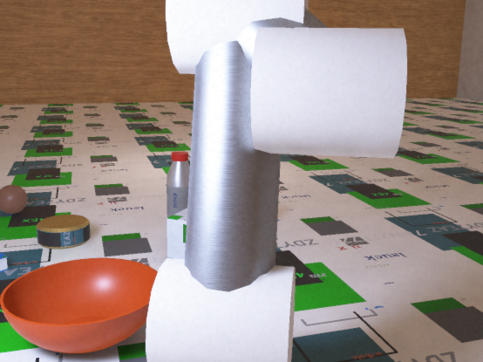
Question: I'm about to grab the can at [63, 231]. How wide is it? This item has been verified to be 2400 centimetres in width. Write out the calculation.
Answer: 2400 centimetres can't be right, so I'll go by the picture.
Distance ≈ 88.5 cm
Opposite edges: (37, 232), (90, 232)
Span in the image = 90 − 37 = 53 px
Focal length ≈ 540 px
Physical span = distance × span in the image / focal length = 88.5 × 53 / 540 = 8.7 cm
